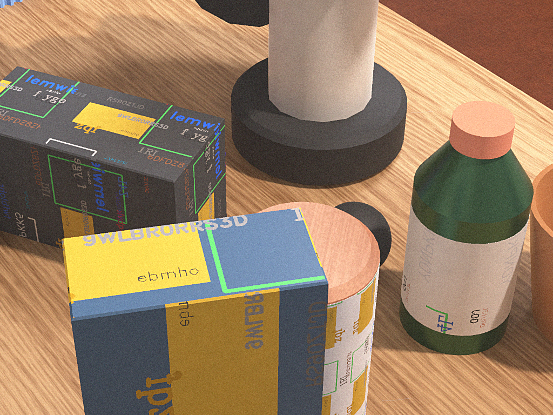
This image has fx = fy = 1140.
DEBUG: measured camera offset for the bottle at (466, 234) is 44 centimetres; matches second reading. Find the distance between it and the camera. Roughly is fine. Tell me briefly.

According to the information above, 44 centimetres.

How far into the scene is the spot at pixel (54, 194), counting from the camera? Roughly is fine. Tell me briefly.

Depth: 51 centimetres.

